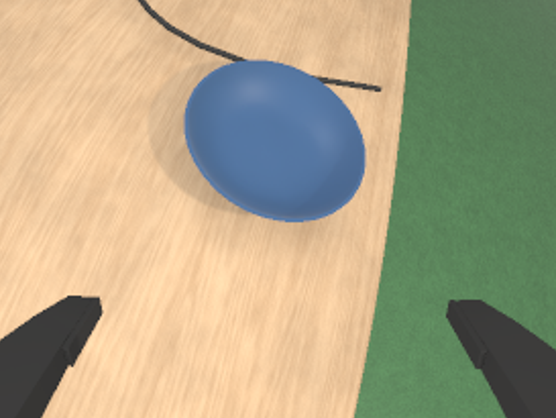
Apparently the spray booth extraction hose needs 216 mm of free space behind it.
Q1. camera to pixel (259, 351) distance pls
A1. 316 mm

